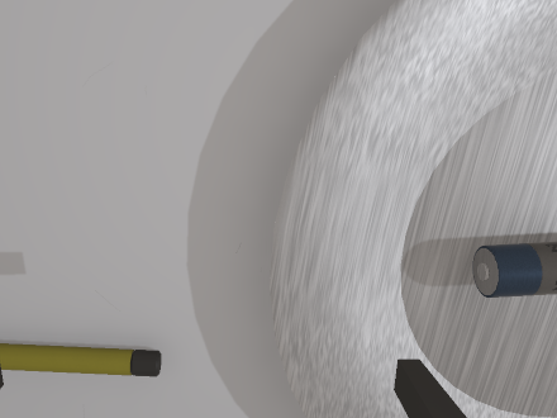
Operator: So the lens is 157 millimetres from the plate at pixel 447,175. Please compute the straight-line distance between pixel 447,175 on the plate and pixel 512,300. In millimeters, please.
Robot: 52 mm
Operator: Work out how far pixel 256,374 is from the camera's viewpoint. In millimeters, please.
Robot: 170 mm
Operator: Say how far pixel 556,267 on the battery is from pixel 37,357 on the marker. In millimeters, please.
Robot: 172 mm
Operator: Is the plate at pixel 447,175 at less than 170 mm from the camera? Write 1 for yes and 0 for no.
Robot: 1
